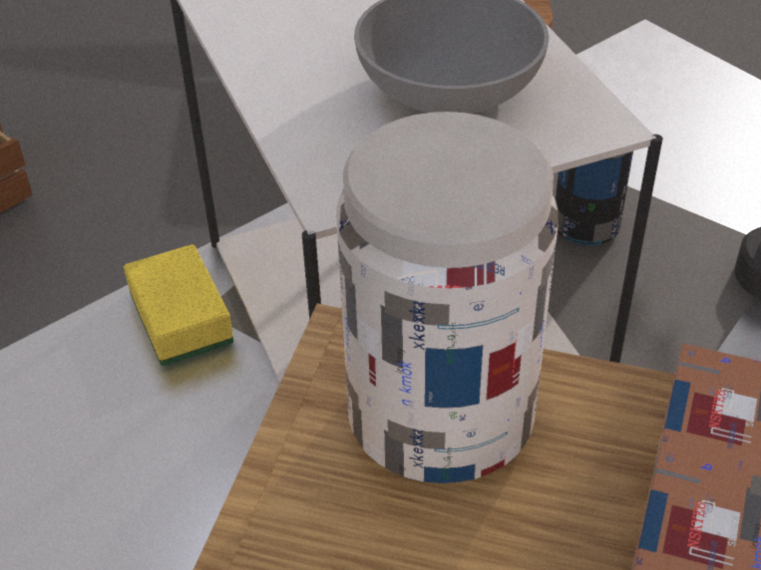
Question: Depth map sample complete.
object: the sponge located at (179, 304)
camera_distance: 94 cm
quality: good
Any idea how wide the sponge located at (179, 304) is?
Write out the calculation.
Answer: Depth = 94.0 cm, as given
Endpoints: (140, 316), (216, 291)
Apparent span = √((216 - 140)² + (316 - 291)²) = 80 px
Focal length ≈ 1130 px
Real span = depth × apparent span / focal length = 94.0 × 80 / 1130 = 6.7 cm
